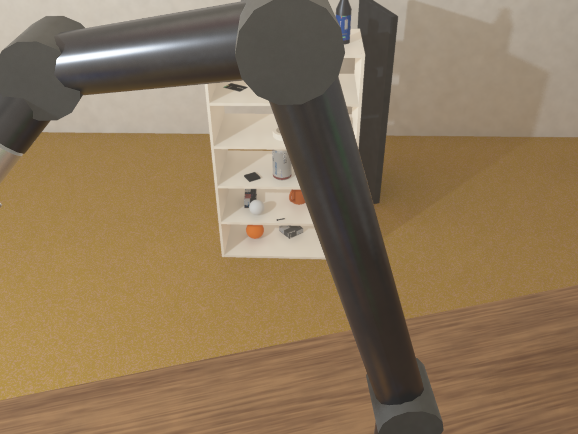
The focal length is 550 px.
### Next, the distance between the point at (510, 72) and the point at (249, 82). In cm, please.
324 centimetres

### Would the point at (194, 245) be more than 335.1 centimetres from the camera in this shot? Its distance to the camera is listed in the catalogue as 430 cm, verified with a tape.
Yes

